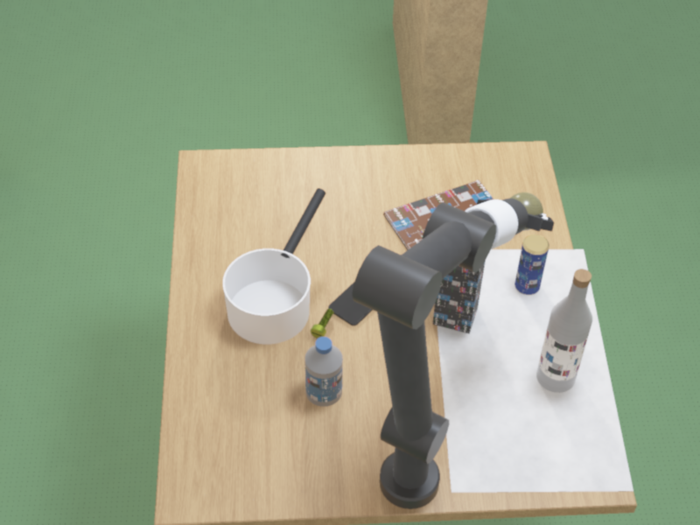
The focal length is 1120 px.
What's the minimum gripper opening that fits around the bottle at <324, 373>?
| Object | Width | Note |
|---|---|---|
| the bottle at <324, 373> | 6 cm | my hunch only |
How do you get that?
Depth ≈ 204.5 cm
Endpoints: (305, 371), (342, 371)
Apparent size = 342 - 305 = 37 px
Real size = depth * apparent size / focal length = 204.5 * 37 / 1120 = 6.8 cm
